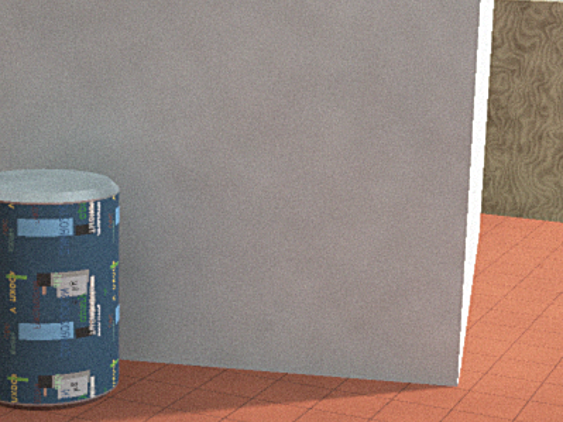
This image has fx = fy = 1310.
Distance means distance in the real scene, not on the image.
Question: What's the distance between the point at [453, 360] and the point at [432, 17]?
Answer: About 7.2 inches apart.

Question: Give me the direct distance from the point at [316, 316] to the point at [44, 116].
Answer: About 7.2 inches, straight-line.

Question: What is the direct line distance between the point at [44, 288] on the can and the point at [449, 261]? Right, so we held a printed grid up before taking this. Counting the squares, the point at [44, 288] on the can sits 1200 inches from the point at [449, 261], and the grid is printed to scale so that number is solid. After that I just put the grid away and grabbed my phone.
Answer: 1200 inches can't be right. It looks like about 8.3 inches.

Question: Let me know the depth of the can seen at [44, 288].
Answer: Somewhere near 25 inches.

